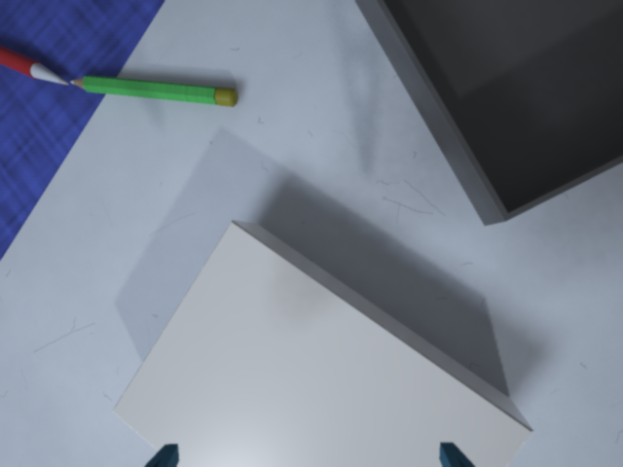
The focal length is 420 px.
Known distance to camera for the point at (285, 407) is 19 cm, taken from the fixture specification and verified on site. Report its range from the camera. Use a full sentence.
The camera sees the point at (285, 407) at a depth of 19 cm.
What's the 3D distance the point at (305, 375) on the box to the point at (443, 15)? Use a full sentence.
A straight line from the point at (305, 375) on the box to the point at (443, 15) would be 19 cm long.
